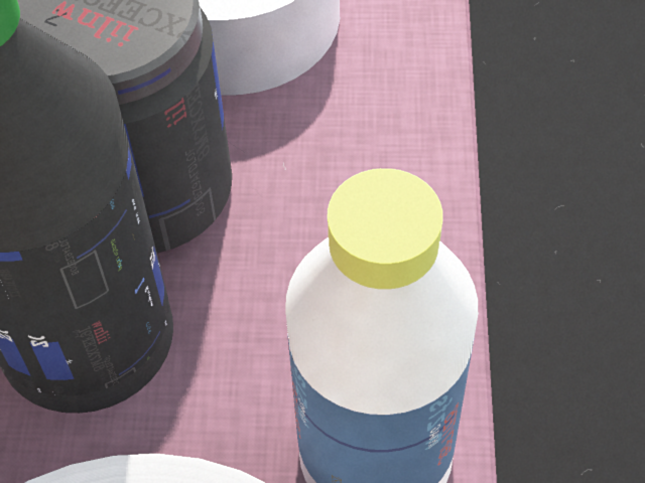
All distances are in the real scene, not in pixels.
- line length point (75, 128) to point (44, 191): 0.02 meters
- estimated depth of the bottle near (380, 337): 0.33 meters
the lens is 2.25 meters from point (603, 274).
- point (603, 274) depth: 2.25 meters
